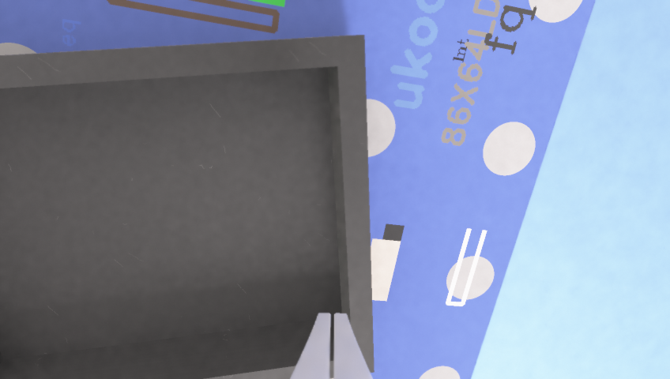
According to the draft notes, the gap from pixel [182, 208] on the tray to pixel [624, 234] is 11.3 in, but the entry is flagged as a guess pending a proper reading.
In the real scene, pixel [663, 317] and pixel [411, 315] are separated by 64.8 in, point to point.
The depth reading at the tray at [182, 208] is 5.7 in.
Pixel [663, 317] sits 55.1 in from the camera.
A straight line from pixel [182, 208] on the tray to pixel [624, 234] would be 57.1 in long.
